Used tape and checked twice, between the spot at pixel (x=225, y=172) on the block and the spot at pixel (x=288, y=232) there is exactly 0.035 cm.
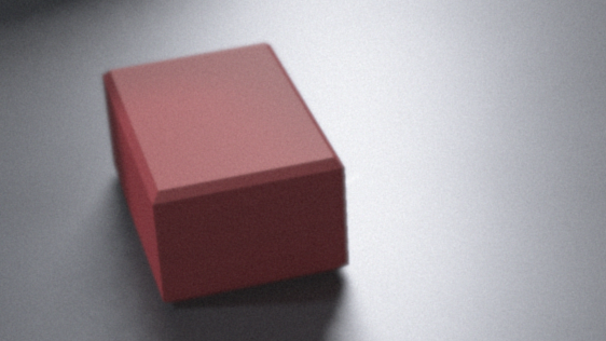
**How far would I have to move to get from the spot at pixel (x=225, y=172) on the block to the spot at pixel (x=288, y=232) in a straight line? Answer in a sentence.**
It looks closer to 1.2 cm, so I'd double-check that 0.035 cm.

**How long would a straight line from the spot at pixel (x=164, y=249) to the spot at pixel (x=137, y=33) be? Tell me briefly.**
Estimated: 8.6 cm.

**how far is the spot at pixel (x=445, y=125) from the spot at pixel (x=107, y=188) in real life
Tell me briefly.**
About 5.5 cm, straight-line.

